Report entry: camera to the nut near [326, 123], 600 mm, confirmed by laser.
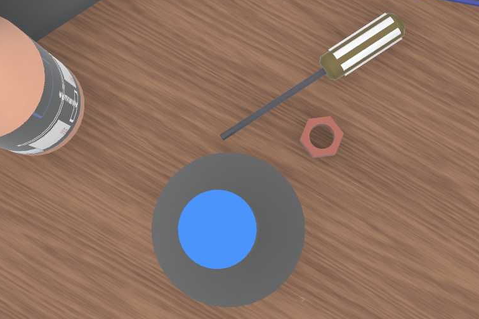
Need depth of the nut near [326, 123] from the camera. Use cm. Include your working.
Distance from the camera ~ 60.0 cm (your figure)
No estimate is needed, so the answer is 60.0 cm.
